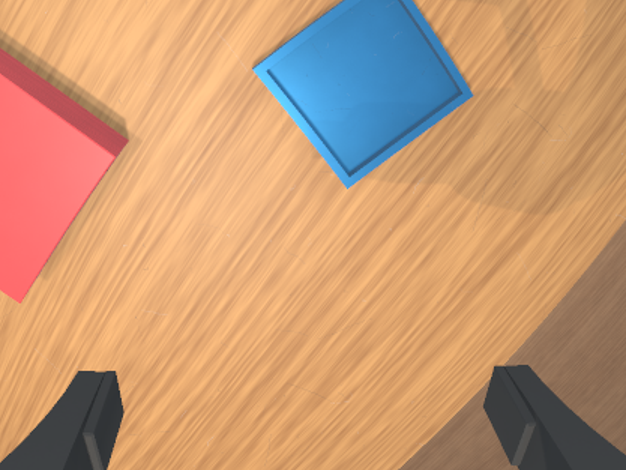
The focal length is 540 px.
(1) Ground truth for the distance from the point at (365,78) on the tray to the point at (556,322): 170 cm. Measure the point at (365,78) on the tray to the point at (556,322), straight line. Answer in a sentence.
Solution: It comes to 170 cm.
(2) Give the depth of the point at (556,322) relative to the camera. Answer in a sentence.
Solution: That's 183.3 cm.
